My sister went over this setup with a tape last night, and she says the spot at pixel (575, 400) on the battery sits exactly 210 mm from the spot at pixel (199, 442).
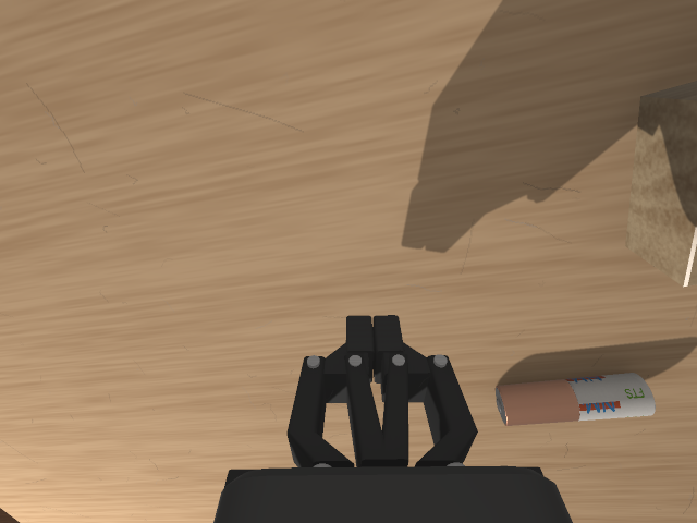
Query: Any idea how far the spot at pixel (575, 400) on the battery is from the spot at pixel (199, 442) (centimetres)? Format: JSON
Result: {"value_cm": 21}
